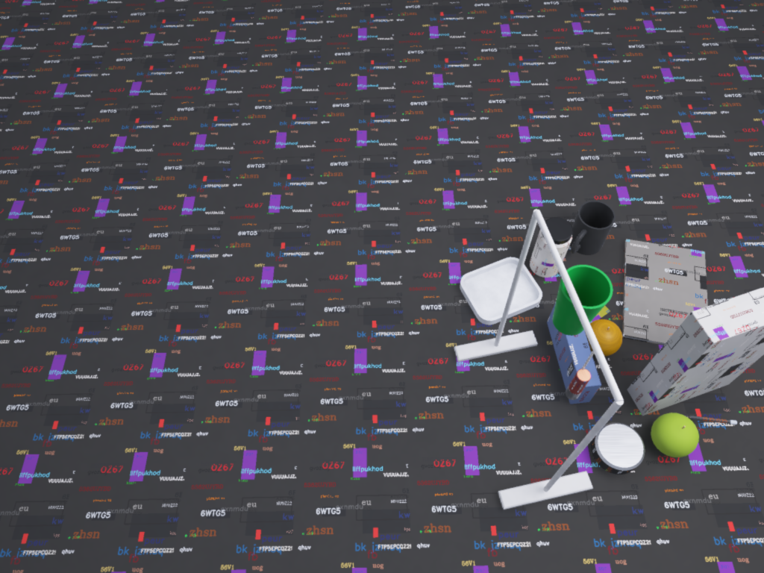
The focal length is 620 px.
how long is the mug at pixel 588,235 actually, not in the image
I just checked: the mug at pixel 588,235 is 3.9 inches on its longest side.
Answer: 3.9 inches
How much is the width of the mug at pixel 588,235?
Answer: 2.4 inches
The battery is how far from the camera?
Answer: 27.8 inches
